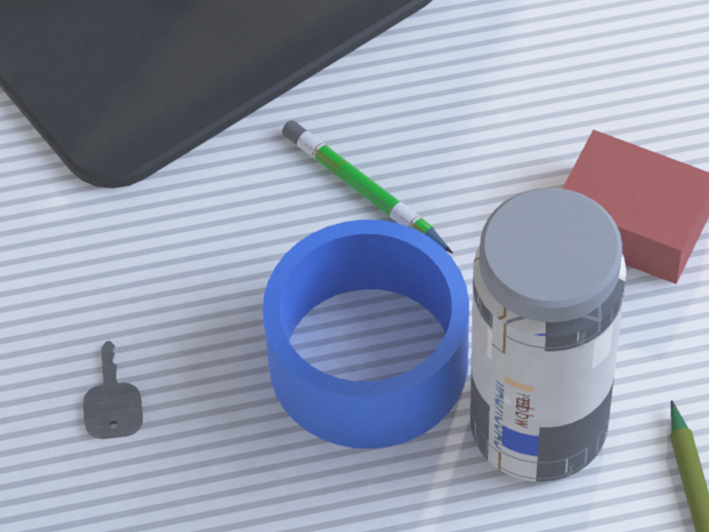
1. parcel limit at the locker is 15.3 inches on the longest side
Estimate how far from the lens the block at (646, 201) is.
Around 46.3 inches.
